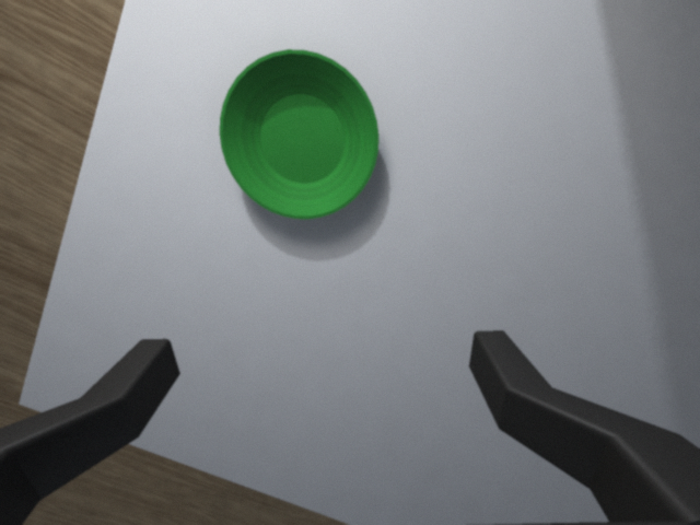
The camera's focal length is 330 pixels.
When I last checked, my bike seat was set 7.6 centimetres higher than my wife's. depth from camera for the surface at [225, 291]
about 38.8 centimetres

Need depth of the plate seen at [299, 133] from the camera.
about 31.4 centimetres

